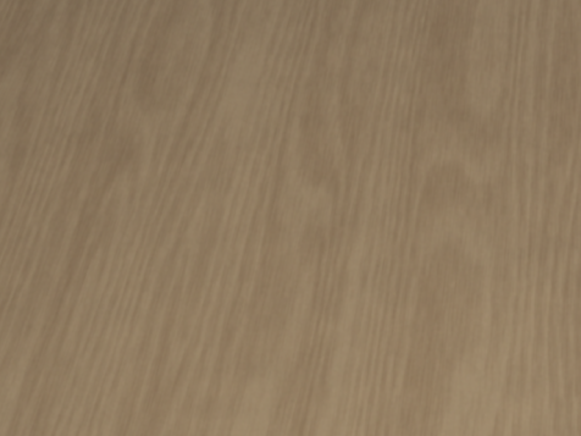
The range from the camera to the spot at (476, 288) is 2.34 m.
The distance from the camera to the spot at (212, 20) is 2.81 m.
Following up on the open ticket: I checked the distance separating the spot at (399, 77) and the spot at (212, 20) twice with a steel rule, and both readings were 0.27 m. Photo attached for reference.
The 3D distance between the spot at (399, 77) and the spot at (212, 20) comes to 0.27 m.
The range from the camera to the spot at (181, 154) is 2.65 m.
